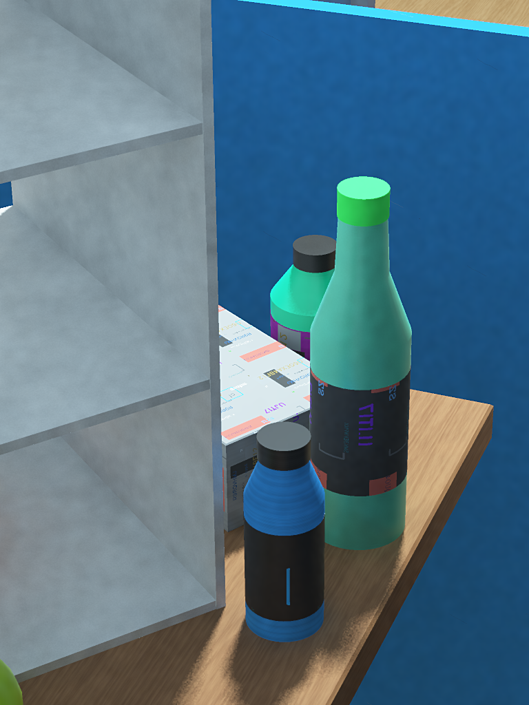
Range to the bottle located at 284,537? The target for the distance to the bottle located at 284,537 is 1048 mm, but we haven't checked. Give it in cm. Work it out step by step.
Actual size ≈ 13.2 cm
Opposite edges: (284, 421), (284, 642)
Size in pixels = 642 − 421 = 221 px
Focal length ≈ 1890 px
Depth = focal length × actual size ÷ size in pixels = 1890 × 13.2 ÷ 221 = 112.9 cm
